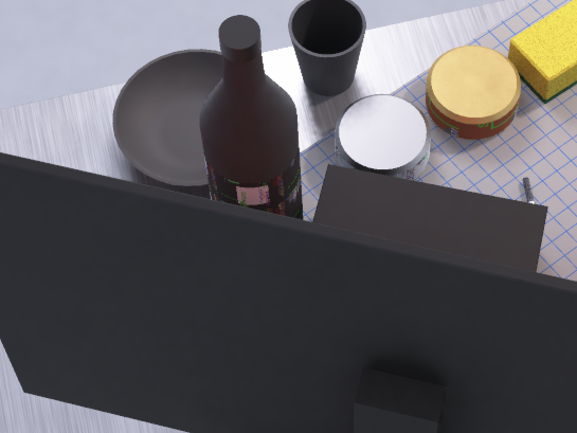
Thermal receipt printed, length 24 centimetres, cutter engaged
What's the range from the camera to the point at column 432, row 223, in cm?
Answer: The distance between the lens and the point at column 432, row 223 is 132.9 centimetres.
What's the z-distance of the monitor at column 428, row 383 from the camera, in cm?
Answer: The camera is separated from the monitor at column 428, row 383 by 104.4 centimetres.
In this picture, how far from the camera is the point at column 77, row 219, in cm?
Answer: The z-distance from the camera to the point at column 77, row 219 is 97.9 centimetres.
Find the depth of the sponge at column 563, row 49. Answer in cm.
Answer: The sponge at column 563, row 49 is at a depth of 145.3 centimetres.
